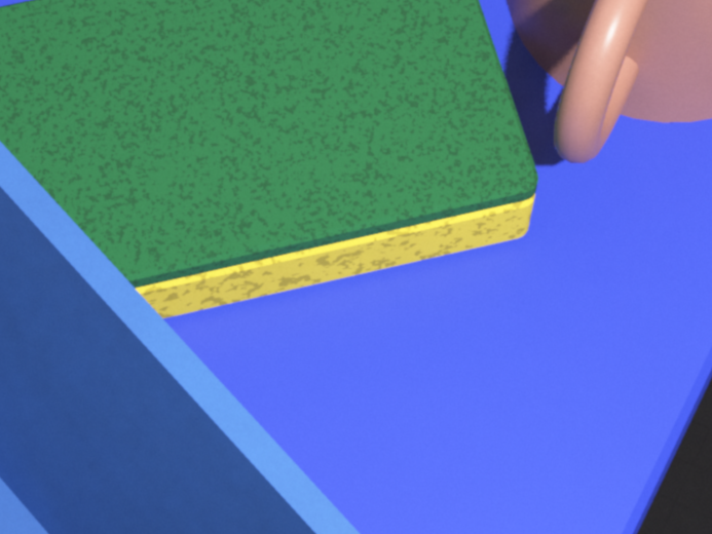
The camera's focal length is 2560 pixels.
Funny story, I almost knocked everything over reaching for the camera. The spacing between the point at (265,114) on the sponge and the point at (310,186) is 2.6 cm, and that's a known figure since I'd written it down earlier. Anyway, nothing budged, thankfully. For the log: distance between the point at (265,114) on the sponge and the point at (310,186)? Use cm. 2.6 cm.
